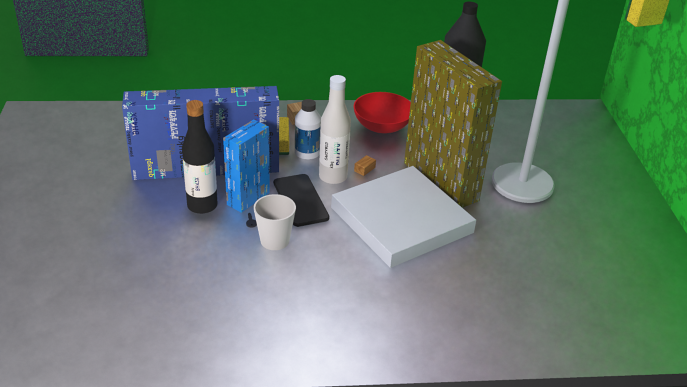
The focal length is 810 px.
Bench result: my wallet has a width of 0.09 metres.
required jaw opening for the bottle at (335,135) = 0.06 metres.
